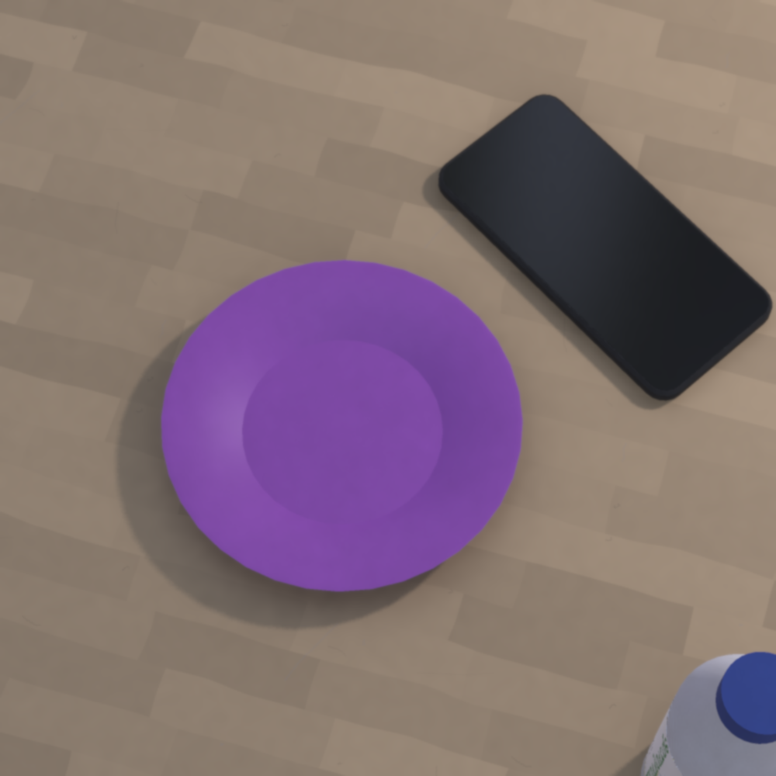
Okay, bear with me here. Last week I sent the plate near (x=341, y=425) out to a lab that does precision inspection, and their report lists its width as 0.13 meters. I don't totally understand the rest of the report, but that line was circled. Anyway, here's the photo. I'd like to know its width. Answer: 0.13 meters
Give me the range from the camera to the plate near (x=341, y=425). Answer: 0.73 meters
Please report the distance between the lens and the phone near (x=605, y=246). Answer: 0.76 meters
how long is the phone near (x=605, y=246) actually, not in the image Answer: 0.13 meters
